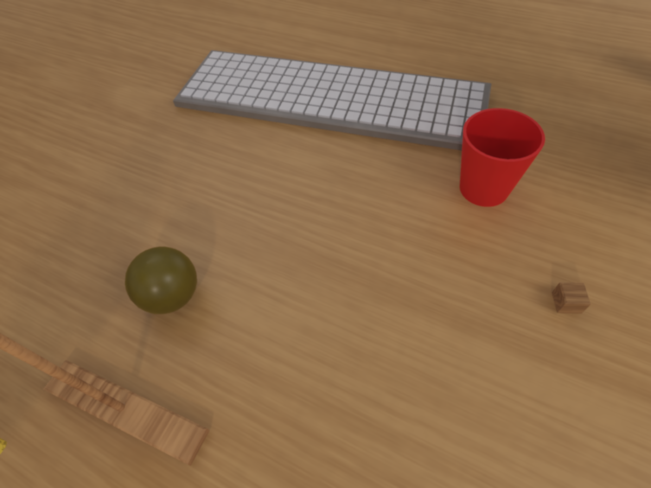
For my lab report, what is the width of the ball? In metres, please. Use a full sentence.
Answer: The ball has a width of 0.064 metres.
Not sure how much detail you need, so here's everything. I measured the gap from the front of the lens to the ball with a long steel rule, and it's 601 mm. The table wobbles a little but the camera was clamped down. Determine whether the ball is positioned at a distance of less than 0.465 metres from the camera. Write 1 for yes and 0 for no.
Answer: 0
